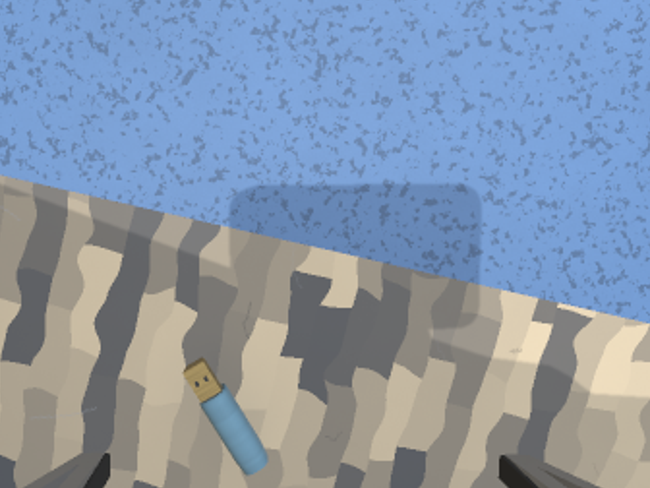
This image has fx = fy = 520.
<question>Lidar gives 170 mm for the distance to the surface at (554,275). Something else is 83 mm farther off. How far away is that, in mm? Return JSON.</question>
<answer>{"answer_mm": 253}</answer>
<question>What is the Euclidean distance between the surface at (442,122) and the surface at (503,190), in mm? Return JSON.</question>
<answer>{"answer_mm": 28}</answer>
